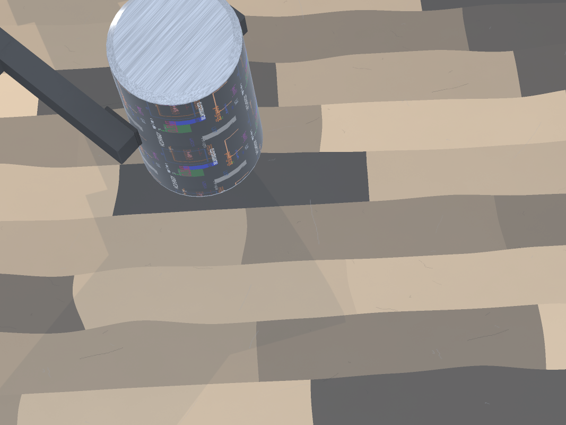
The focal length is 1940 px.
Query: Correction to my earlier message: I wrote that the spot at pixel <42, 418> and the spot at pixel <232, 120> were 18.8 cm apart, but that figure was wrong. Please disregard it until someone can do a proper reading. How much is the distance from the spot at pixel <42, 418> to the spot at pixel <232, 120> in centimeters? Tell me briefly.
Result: Just about 22.4 cm.
